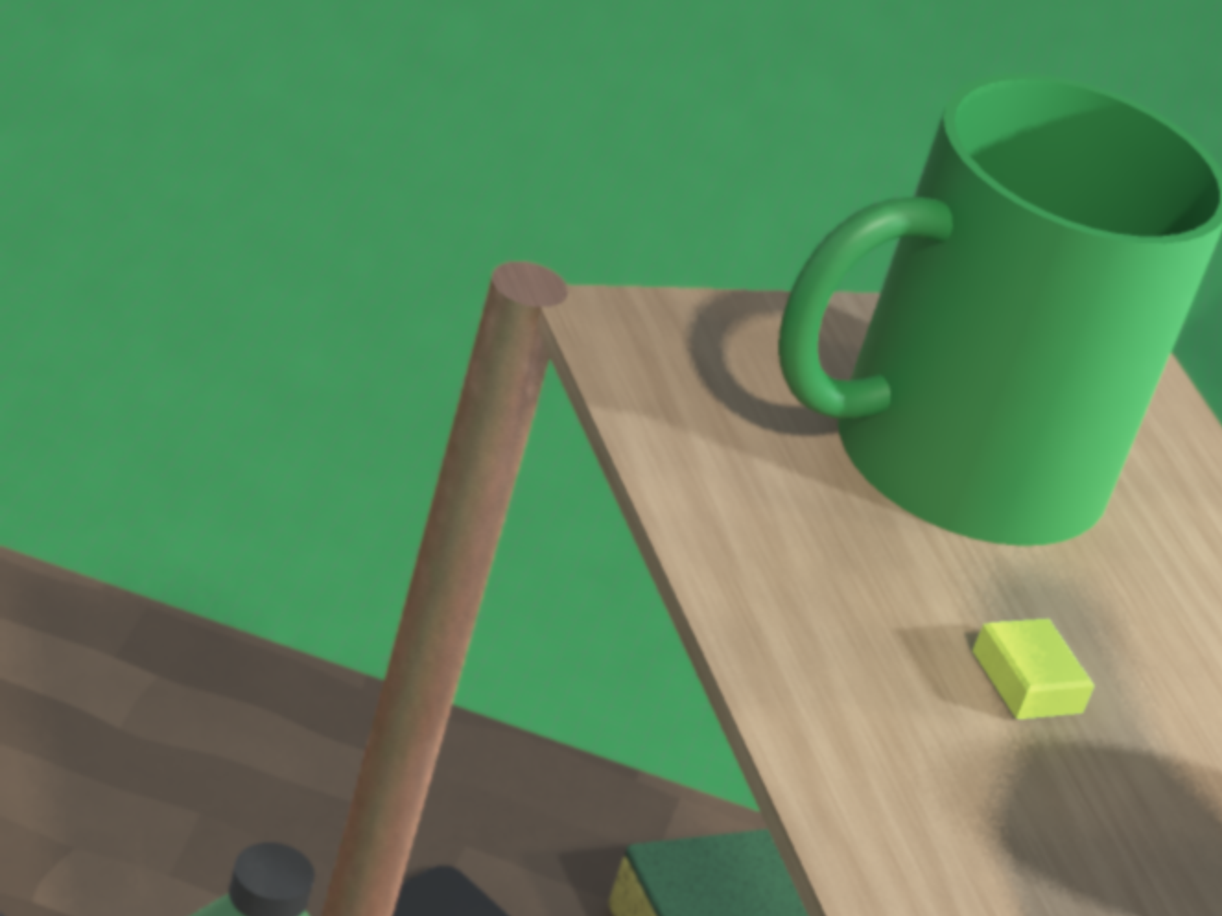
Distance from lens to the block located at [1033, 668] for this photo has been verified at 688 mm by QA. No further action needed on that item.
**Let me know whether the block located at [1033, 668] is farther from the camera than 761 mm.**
Nope.

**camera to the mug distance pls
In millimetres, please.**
702 mm.

